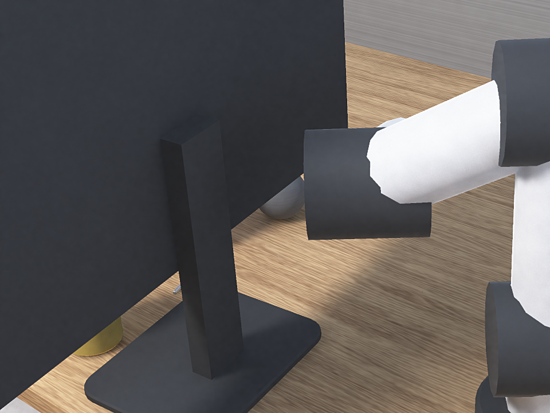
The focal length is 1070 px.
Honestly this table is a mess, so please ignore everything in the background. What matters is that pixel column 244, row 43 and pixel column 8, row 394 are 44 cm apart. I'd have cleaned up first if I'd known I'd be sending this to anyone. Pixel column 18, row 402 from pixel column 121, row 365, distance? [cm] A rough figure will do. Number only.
111

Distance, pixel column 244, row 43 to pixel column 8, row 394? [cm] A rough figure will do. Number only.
44

